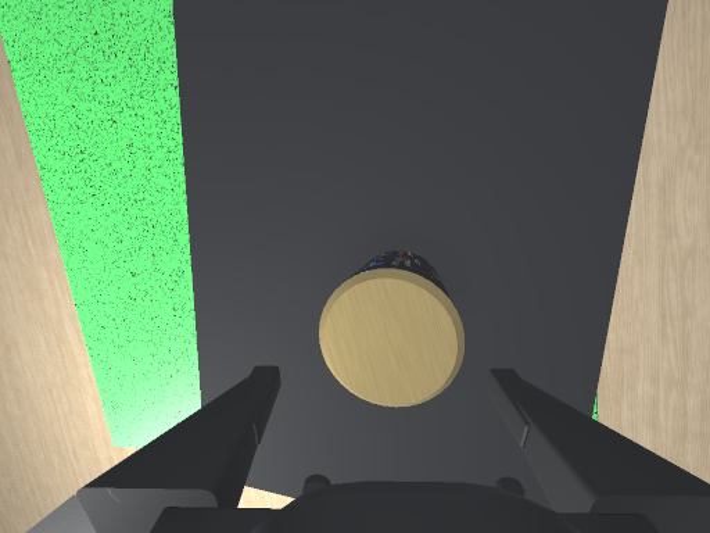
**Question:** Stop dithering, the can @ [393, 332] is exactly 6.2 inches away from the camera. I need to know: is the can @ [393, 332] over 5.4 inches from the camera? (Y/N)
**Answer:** Y

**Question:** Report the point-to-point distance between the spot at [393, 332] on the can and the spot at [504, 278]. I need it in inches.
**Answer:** roughly 6.6 inches

